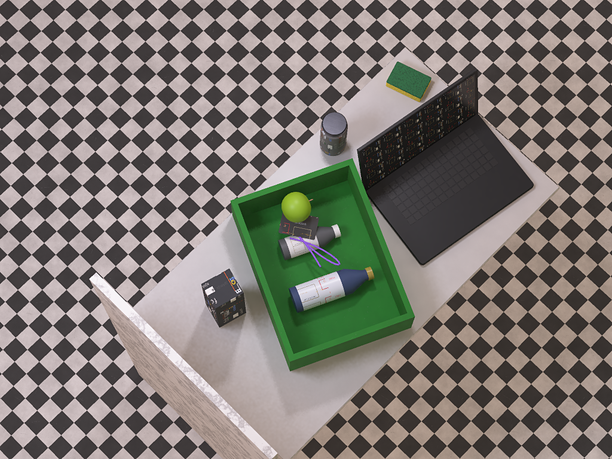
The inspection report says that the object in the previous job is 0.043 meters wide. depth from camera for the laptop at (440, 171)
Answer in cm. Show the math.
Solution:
Real span ≈ 34.0 cm
Endpoints: (381, 213), (495, 135)
Span in the image = √((495 − 381)² + (213 − 135)²) = 138 px
Focal length ≈ 1550 px
Distance = focal length × real span ÷ span in the image = 1550 × 34.0 ÷ 138 = 381.9 cm
